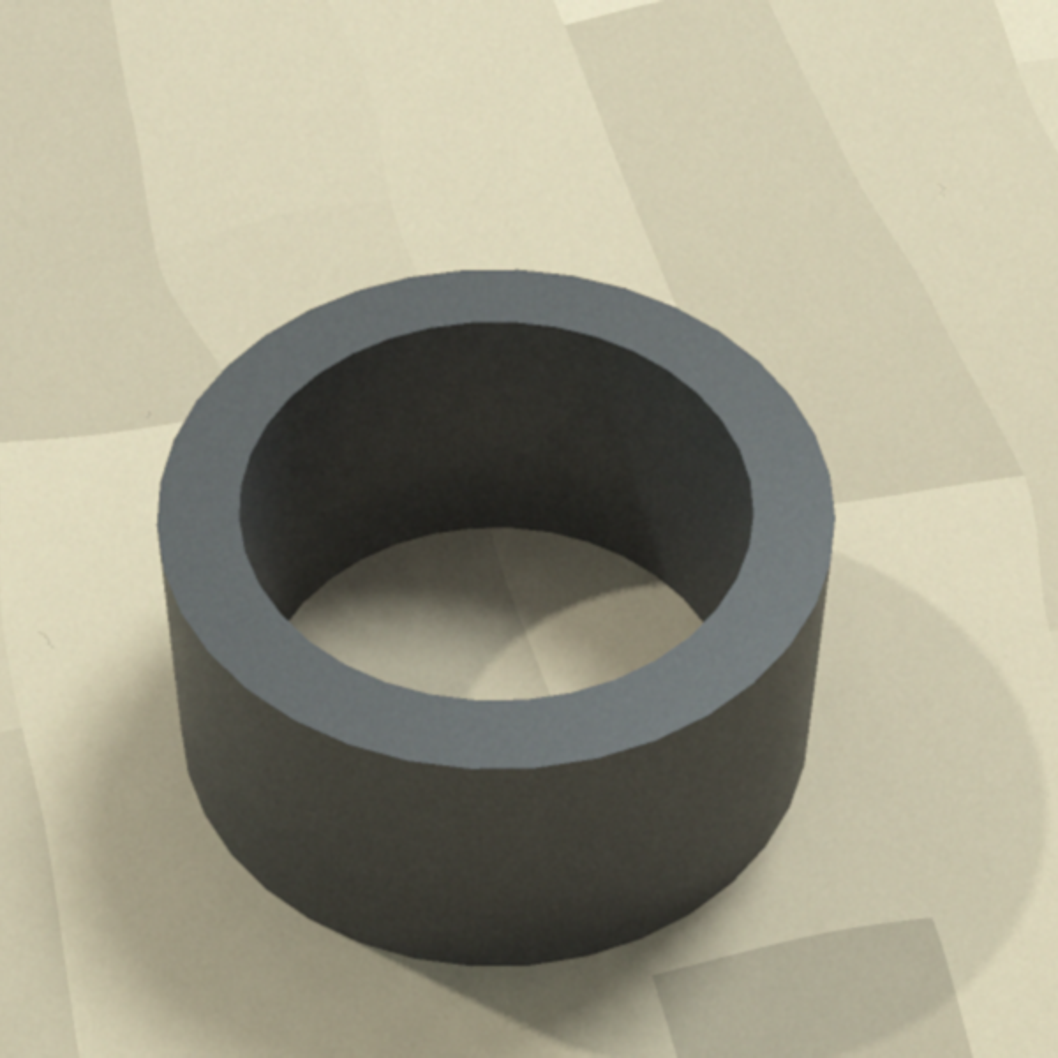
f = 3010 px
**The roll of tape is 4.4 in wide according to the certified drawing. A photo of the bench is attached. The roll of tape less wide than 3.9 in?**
No.

